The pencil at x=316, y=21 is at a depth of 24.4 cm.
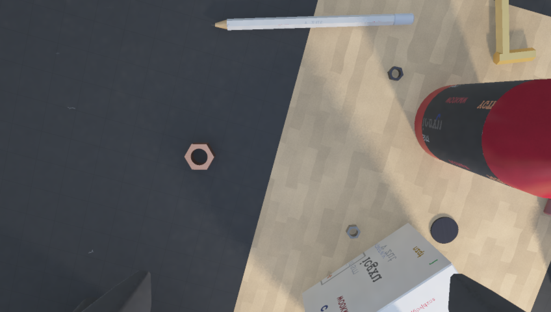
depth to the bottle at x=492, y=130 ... 16.9 cm
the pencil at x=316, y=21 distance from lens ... 24.4 cm
